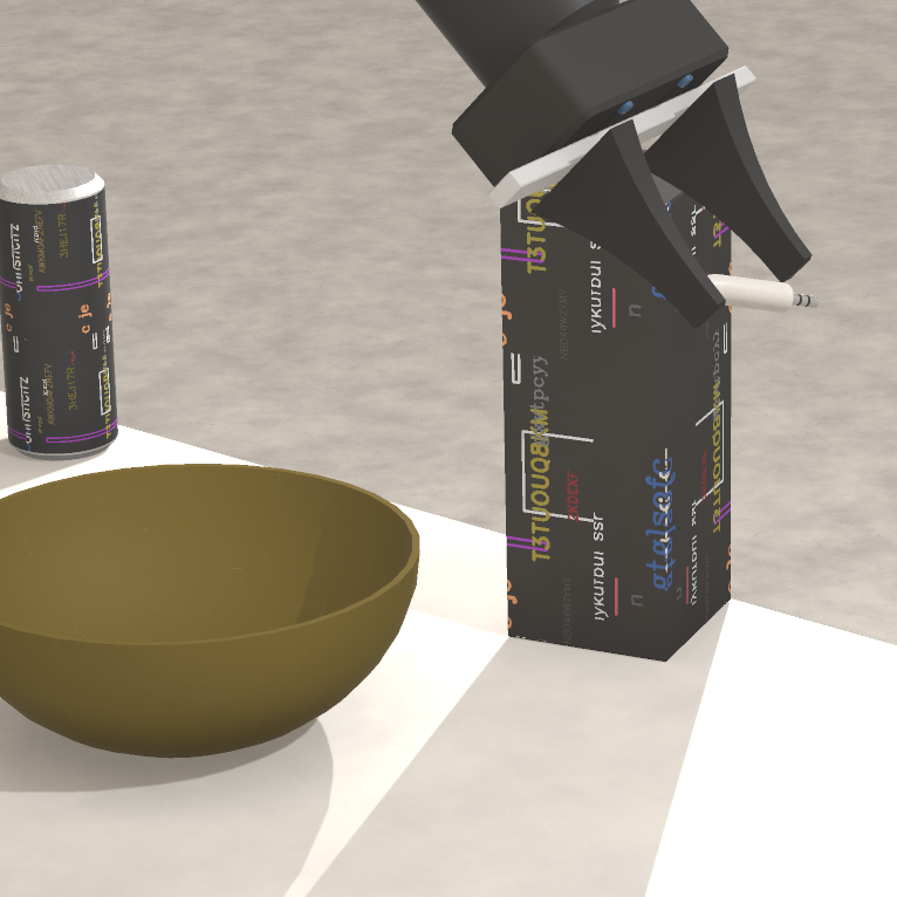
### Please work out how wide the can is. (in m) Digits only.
0.05

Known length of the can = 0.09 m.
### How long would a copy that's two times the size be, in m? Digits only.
0.18

